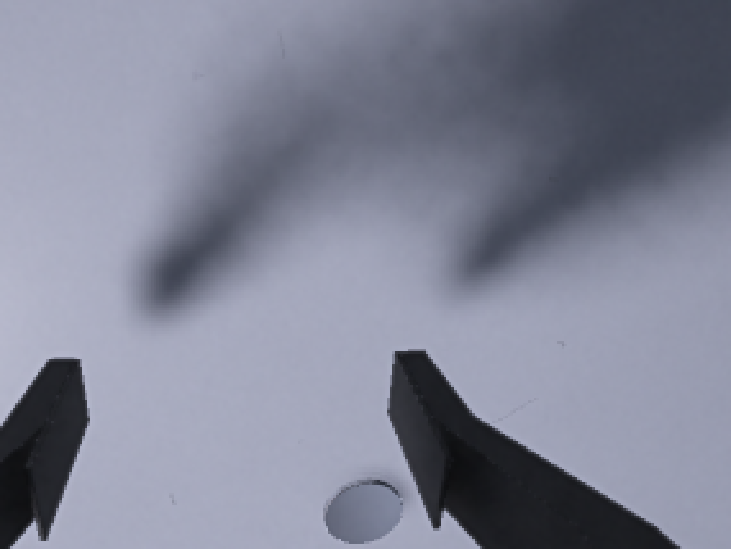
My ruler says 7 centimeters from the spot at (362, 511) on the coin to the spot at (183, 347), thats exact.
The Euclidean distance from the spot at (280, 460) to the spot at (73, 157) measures 9 centimeters.
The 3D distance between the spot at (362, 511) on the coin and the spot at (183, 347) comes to 7 centimeters.
